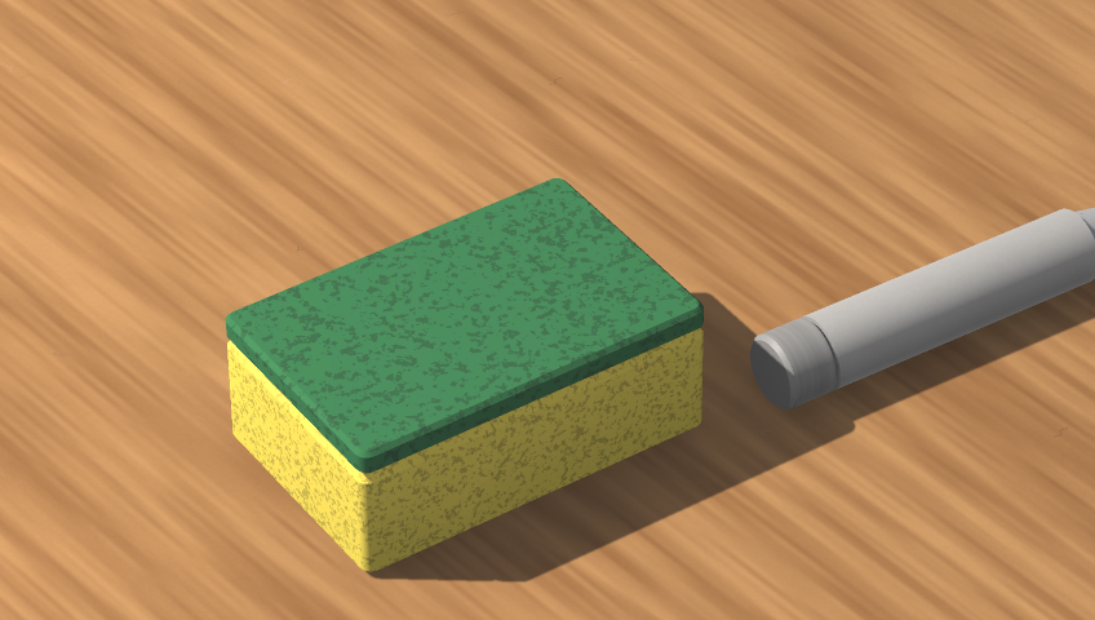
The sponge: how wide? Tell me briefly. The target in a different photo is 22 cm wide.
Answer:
The sponge has a width of 6.3 cm.
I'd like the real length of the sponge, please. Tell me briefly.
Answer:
The longest visible dimension of the sponge is 9.5 cm.
